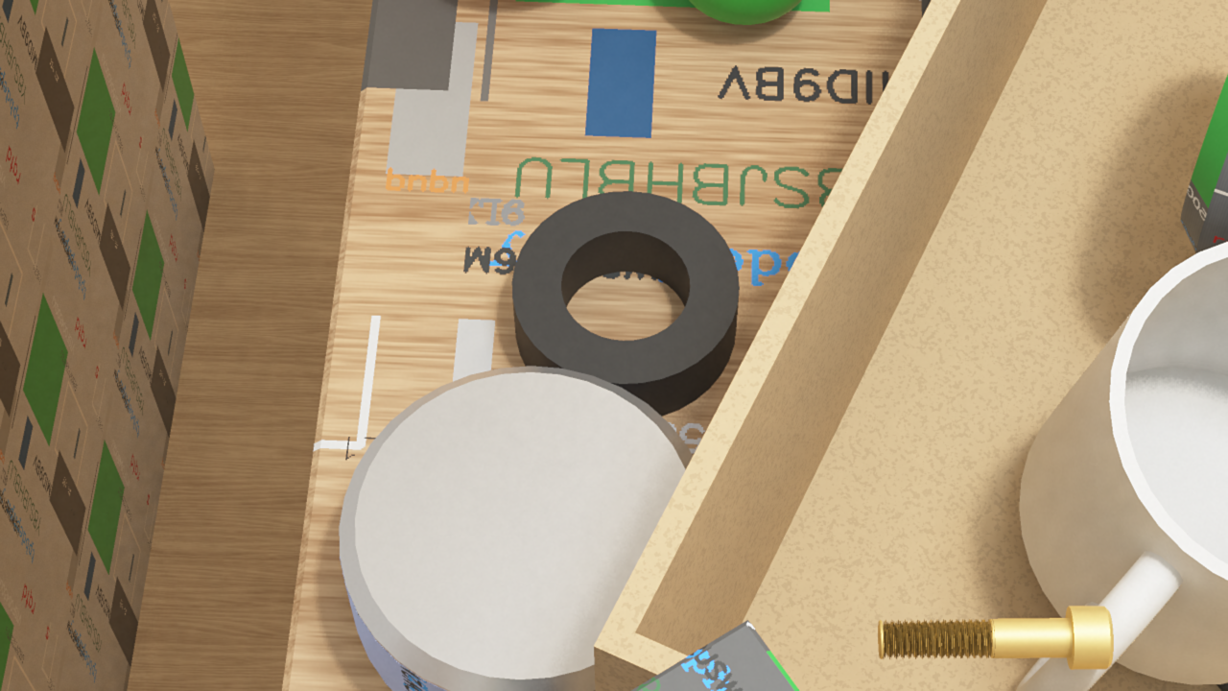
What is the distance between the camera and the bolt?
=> Its depth is about 448mm.
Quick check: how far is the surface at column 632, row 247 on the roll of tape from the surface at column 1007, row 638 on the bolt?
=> Approximately 172mm.
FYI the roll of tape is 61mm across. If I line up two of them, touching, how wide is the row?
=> It works out to 122mm.
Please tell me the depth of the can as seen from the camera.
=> 543mm.
